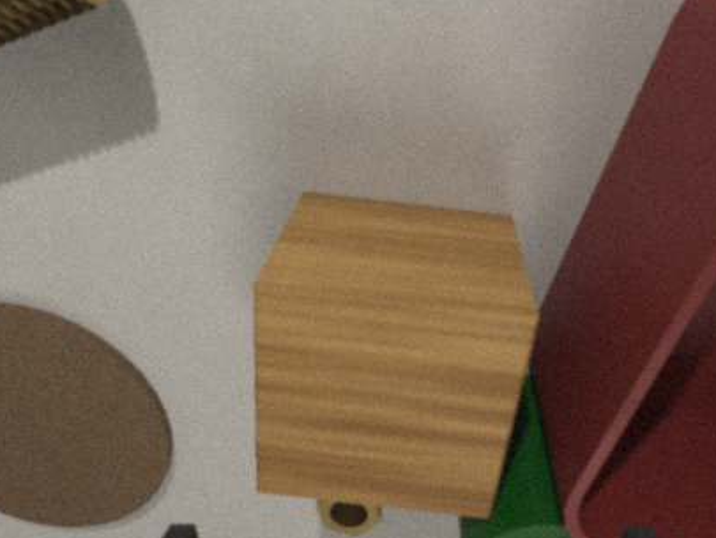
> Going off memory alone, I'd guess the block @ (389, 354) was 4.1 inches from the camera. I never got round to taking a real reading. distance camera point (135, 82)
About 6.5 inches.
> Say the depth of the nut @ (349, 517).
About 8.5 inches.
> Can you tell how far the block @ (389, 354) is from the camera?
About 5 inches.
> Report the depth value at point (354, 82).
About 6.3 inches.
